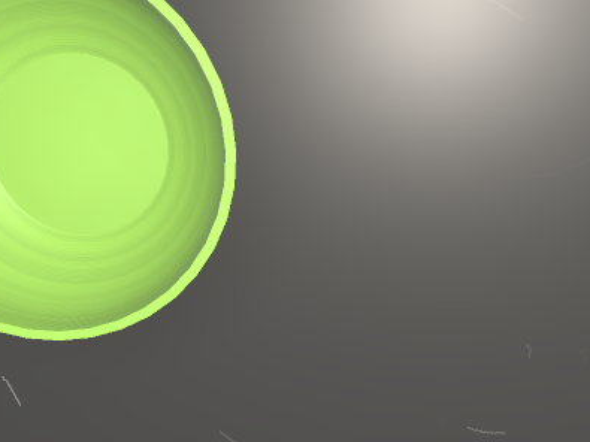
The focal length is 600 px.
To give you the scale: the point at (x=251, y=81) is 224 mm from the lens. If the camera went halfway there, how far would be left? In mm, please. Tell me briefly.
Going by the figure you gave, it's 112 mm.
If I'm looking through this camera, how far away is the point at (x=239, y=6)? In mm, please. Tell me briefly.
The camera is 219 mm from the point at (x=239, y=6).
